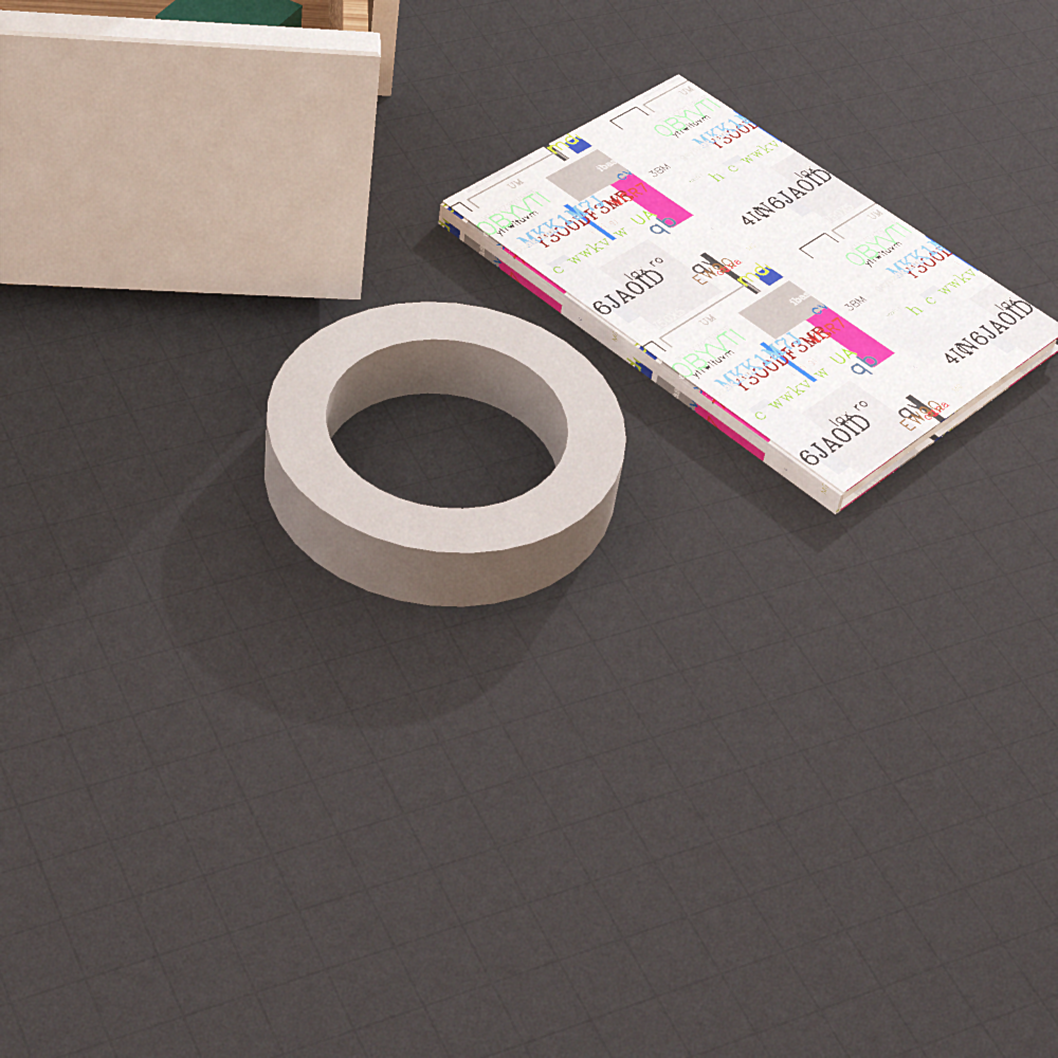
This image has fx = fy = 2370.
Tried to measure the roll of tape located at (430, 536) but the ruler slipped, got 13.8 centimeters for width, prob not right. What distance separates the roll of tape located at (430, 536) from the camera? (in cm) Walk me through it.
Physical size: about 10.9 cm
Endpoints: (267, 425), (618, 483)
Size in the image = sqrt((618 - 267)^2 + (483 - 425)^2) = 356 px
Depth = focal length * physical size / size in the image = 2370 * 10.9 / 356 = 72.6 cm
